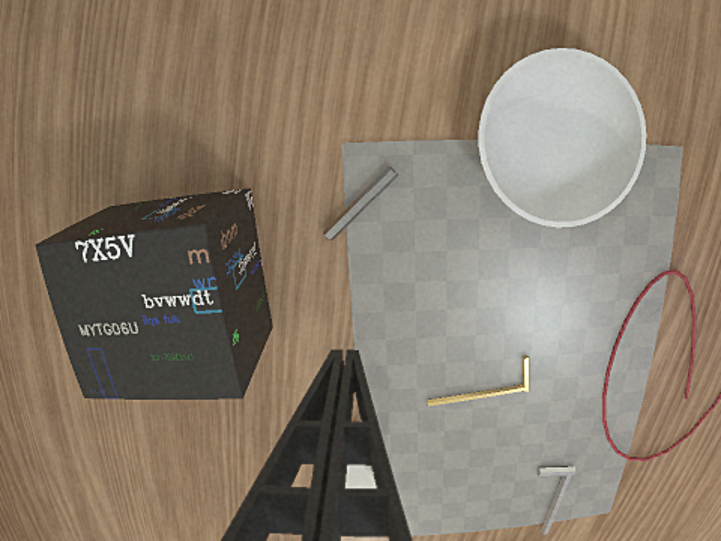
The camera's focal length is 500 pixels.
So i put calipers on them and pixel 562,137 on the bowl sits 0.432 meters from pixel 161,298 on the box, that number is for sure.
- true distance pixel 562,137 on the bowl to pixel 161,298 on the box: 0.432 meters
